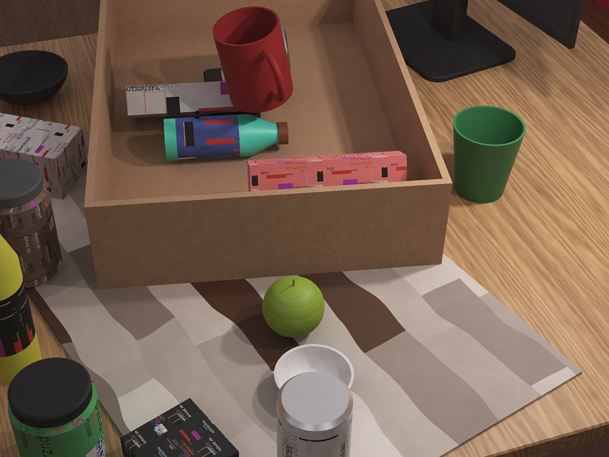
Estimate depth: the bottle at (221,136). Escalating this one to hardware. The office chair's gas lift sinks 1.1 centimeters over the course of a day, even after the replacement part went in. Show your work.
True size ≈ 16.1 cm
Edge pixels: (165, 140), (287, 132)
Apparent size = √((287 − 165)² + (140 − 132)²) = 122 px
Focal length ≈ 970 px
Depth = focal length × true size / apparent size = 970 × 16.1 / 122 = 128.0 cm
